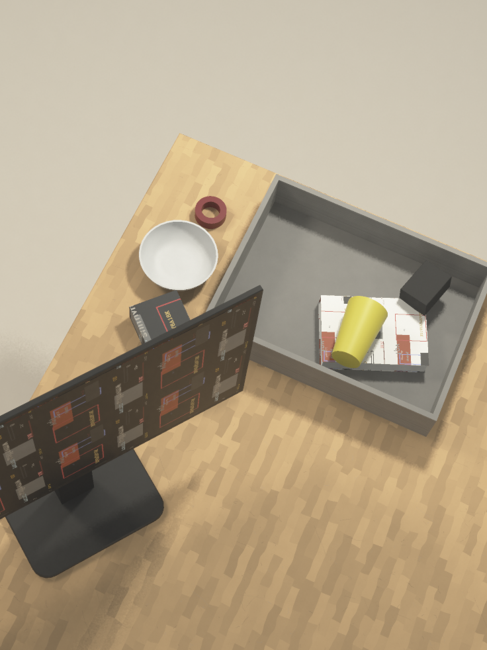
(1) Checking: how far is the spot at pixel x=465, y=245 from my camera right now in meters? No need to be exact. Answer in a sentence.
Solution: The depth of the spot at pixel x=465, y=245 is 3 meters.
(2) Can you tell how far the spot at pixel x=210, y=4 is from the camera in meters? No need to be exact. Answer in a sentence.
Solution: The spot at pixel x=210, y=4 is at a depth of 3.2 meters.
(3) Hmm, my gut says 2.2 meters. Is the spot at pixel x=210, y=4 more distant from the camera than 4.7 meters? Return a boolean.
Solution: False
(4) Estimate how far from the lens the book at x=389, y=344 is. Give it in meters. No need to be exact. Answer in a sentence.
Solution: The distance from the camera to the book at x=389, y=344 is 1.9 meters.
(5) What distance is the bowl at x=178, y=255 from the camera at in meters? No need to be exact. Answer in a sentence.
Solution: The depth of the bowl at x=178, y=255 is 2 meters.
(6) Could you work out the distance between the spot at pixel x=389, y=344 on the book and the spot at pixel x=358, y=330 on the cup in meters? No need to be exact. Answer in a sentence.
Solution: Taking depth into account, the spot at pixel x=389, y=344 on the book and the spot at pixel x=358, y=330 on the cup are 0.1 meters apart.
